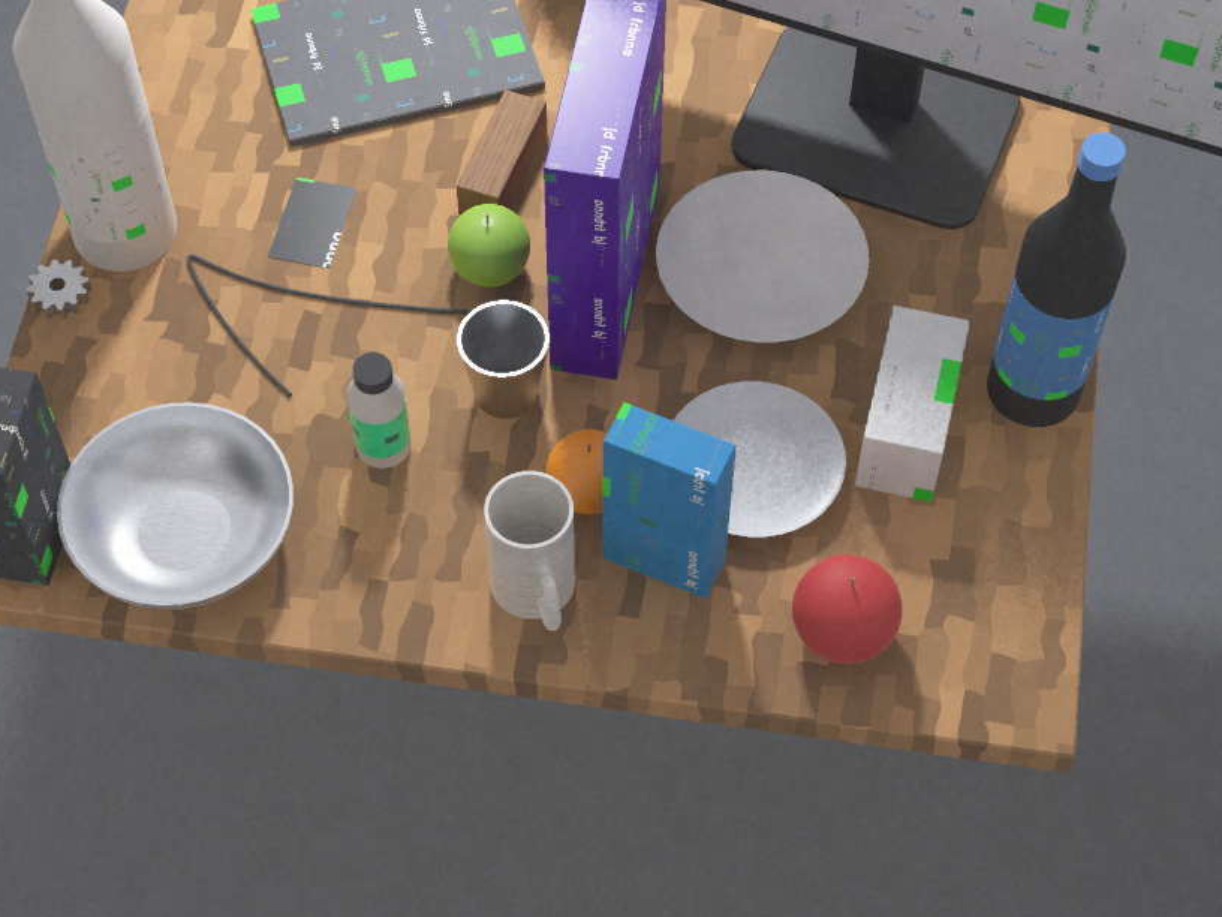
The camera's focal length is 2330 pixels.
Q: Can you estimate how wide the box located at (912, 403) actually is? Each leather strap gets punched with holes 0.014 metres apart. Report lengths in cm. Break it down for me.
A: Distance from the camera: about 179.2 cm
Edge pixels: (873, 395), (950, 411)
Size in the image = sqrt((950 - 873)^2 + (411 - 395)^2) = 79 px
True size = distance from the camera * size in the image / focal length = 179.2 * 79 / 2330 = 6.1 cm
